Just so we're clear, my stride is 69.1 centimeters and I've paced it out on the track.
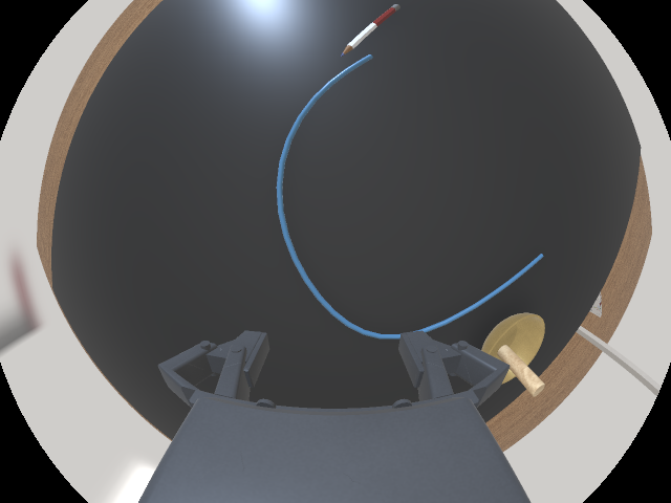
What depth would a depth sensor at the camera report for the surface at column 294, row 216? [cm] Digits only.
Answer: 19.6
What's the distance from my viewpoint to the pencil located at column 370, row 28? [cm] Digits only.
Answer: 14.2
